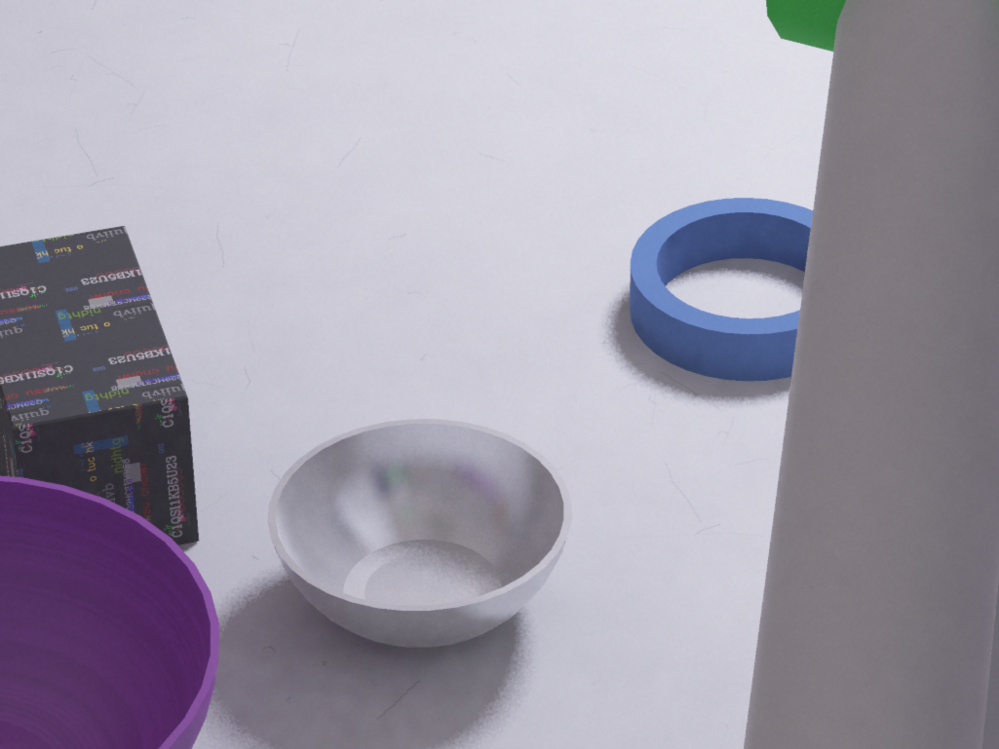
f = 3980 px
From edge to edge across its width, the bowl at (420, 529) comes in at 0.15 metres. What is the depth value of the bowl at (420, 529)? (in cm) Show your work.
Real size = 15.0 cm (your figure)
Opposite edges: (270, 533), (567, 533)
Size in pixels = 567 - 270 = 297 px
Distance = focal length · real size / size in pixels = 3980 · 15.0 / 297 = 201.0 cm
